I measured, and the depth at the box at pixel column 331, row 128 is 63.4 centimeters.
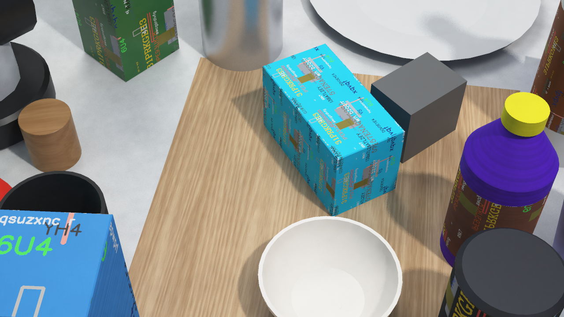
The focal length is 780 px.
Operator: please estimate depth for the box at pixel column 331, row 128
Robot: 63.4 centimeters.
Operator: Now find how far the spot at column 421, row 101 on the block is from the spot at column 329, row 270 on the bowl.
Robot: 16.9 centimeters.
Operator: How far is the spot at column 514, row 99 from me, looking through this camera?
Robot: 53.2 centimeters.
